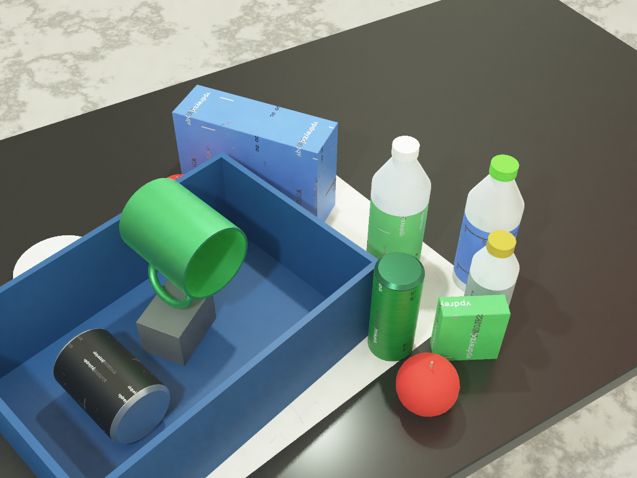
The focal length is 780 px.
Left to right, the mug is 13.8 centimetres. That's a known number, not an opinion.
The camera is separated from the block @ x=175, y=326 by 85.2 centimetres.
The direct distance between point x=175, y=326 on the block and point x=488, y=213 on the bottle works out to 36.8 centimetres.
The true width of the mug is 13.8 centimetres.
